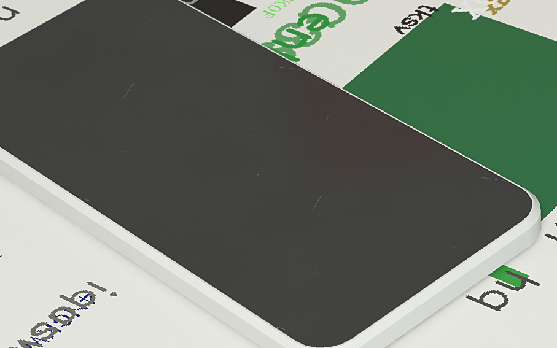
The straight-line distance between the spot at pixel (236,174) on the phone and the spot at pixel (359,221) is 1.4 inches.
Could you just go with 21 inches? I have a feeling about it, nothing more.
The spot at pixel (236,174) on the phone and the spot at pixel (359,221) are 1.4 inches apart.
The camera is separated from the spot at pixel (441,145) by 23.1 inches.
